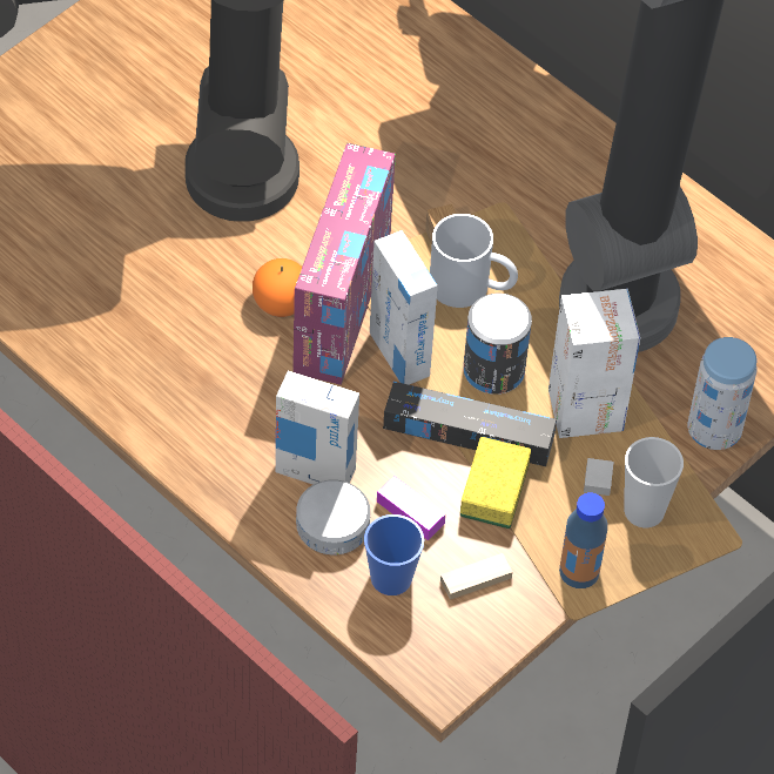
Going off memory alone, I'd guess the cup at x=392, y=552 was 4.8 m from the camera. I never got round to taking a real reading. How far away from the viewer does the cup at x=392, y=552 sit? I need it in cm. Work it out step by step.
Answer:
Actual span ≈ 6.0 cm
Edges: (367, 554), (419, 554)
Apparent span = 419 - 367 = 52 px
Focal length ≈ 2970 px
Distance from the camera = focal length × actual span / apparent span = 2970 × 6.0 / 52 = 342.7 cm
